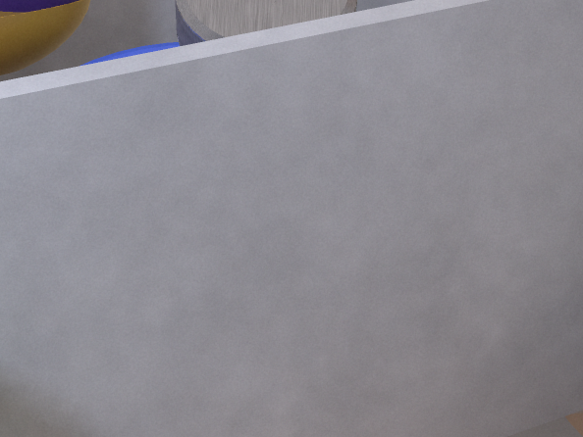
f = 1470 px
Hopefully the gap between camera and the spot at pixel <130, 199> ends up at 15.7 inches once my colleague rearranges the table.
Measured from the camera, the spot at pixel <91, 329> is 20.8 inches away.
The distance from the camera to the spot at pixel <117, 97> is 19.2 inches.
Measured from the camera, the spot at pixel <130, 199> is 20 inches away.
